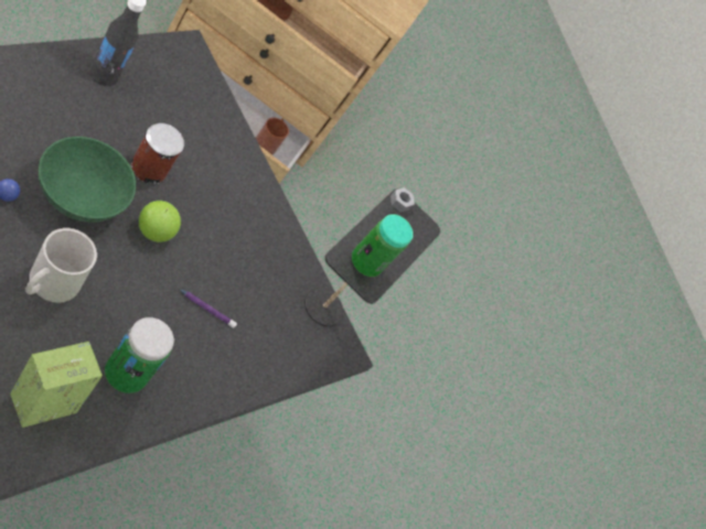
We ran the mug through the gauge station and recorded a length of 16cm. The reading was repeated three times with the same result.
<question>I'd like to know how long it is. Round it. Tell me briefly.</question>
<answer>16cm, going by the figure you gave.</answer>
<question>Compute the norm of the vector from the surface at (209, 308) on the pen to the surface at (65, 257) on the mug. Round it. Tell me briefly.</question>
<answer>Straight line: 34cm.</answer>
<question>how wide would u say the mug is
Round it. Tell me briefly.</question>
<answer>10cm wide.</answer>
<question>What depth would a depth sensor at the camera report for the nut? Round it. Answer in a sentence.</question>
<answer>The camera is 241cm from the nut.</answer>
